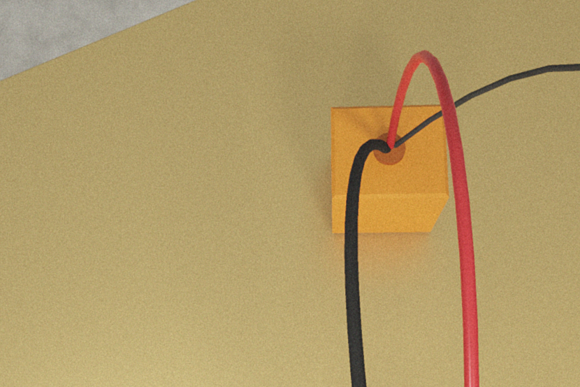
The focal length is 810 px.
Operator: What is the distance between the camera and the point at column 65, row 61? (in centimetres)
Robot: approximately 59.4 cm
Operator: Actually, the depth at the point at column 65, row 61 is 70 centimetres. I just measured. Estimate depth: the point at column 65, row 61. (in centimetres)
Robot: 70 cm
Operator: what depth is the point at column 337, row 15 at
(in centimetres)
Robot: approximately 69.7 cm
